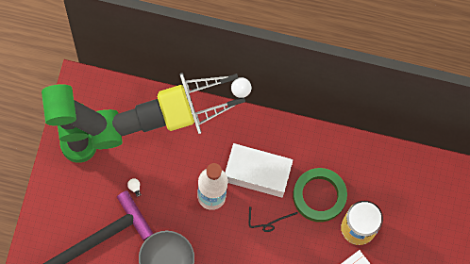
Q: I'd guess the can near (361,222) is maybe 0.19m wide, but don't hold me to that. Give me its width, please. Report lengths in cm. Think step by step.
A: Depth ≈ 266.0 cm
Endpoints: (347, 214), (377, 231)
Apparent span = √((377 - 347)² + (231 - 214)²) = 34 px
Focal length ≈ 1310 px
Physical span = depth · apparent span / focal length = 266.0 · 34 / 1310 = 6.9 cm
